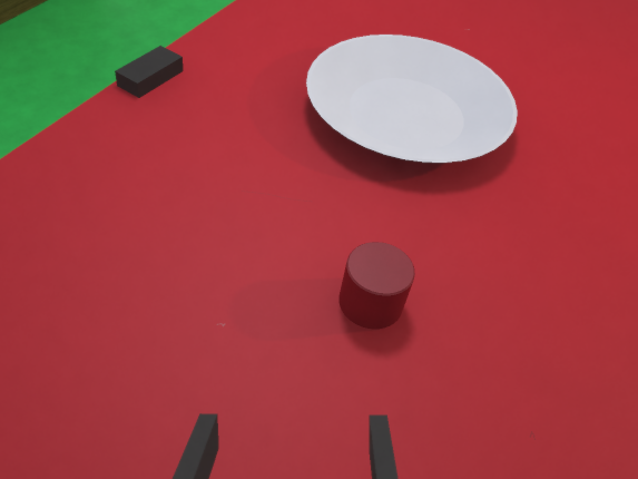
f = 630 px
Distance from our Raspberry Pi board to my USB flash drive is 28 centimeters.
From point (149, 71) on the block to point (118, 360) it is 24 centimeters.
